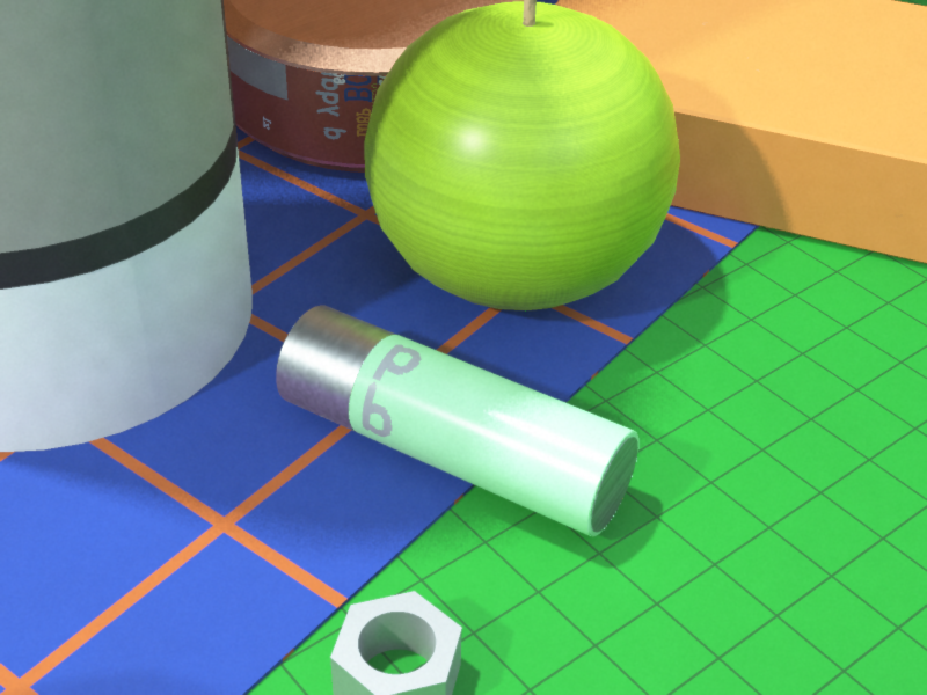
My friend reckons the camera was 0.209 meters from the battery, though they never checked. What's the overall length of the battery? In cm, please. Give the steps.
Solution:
Distance from the camera ~ 25.7 cm
Edge pixels: (282, 347), (626, 489)
Apparent size = sqrt((626 - 282)**2 + (489 - 347)**2) = 372 px
Focal length ~ 1350 px
Physical size = distance from the camera * apparent size / focal length = 25.7 * 372 / 1350 = 7.1 cm
